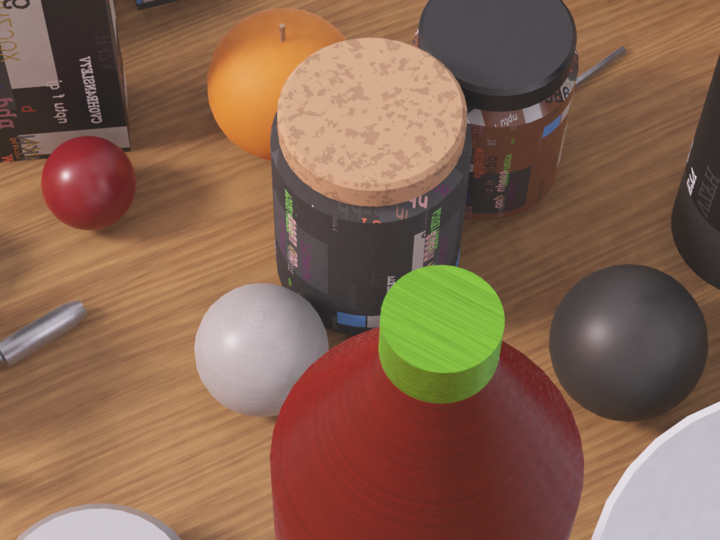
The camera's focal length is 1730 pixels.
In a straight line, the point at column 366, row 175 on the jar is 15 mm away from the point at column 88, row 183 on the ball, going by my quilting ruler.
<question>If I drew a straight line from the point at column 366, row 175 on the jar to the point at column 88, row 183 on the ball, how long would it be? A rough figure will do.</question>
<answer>It looks closer to 15 centimetres, so I'd double-check that 15 mm.</answer>
